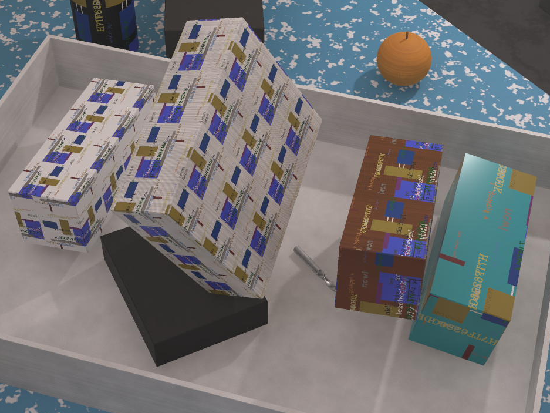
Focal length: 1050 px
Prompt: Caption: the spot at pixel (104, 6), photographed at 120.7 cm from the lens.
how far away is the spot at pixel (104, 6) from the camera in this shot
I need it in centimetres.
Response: 120.7 cm.

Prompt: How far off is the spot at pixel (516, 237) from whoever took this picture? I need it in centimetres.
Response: 98.5 cm.

